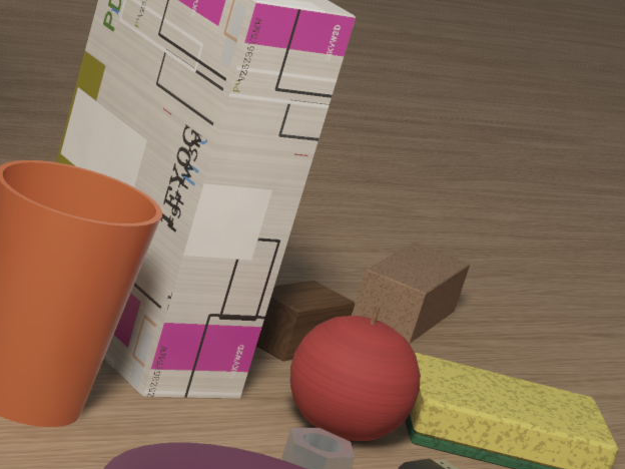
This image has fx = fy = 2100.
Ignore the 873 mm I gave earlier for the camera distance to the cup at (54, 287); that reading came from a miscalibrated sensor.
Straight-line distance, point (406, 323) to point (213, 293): 232 mm.
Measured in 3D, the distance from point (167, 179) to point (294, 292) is 165 mm.
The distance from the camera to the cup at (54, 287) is 993 mm.
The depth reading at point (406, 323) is 1299 mm.
